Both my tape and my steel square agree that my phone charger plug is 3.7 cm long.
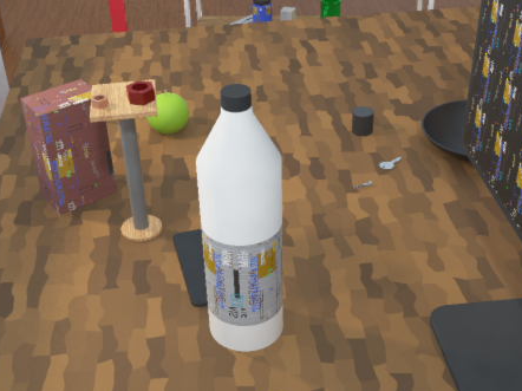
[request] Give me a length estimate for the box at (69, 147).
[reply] Approx. 17.5 cm.
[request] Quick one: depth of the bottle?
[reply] Approx. 79.6 cm.
